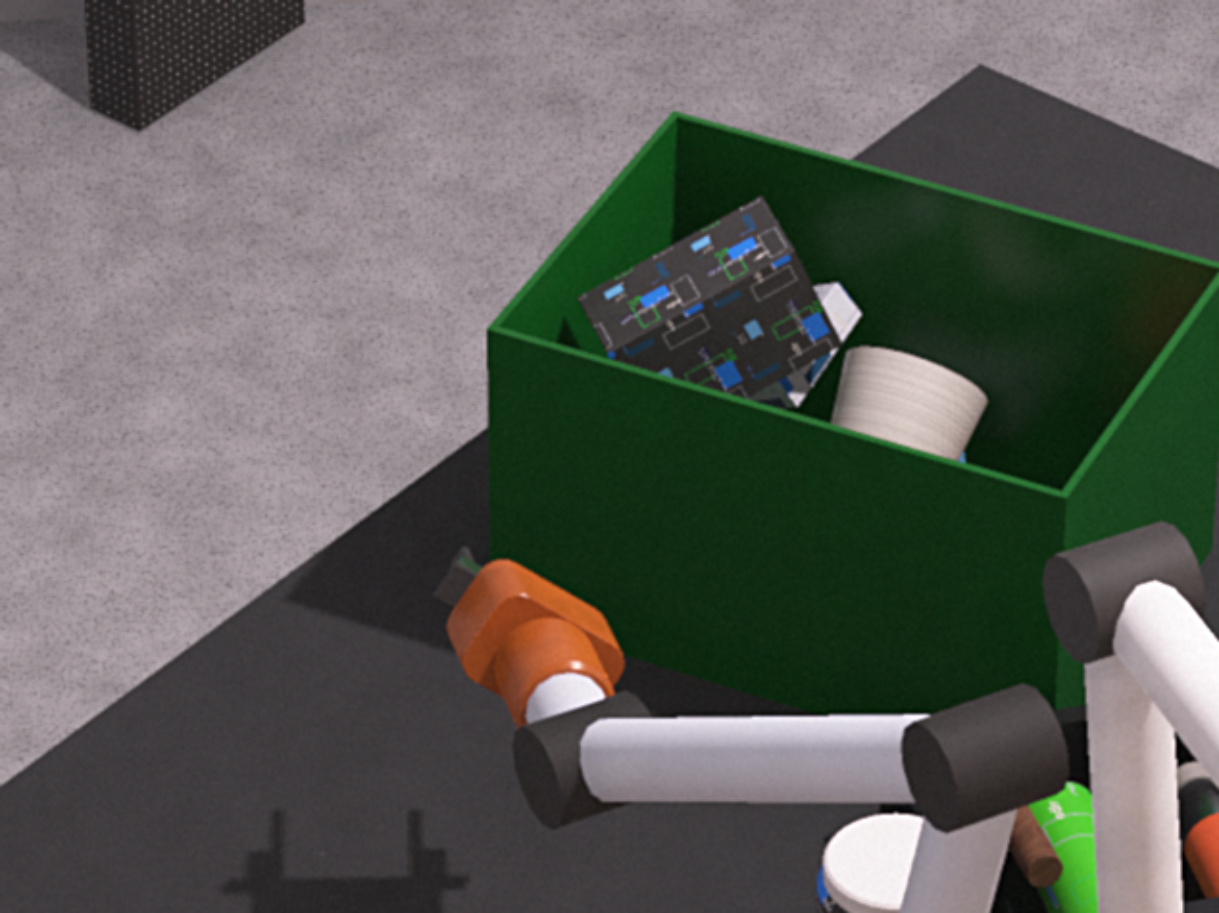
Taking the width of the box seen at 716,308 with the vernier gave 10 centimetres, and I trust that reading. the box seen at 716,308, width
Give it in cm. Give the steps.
Real size ≈ 10.0 cm (given)
So the width is 10.0 cm.
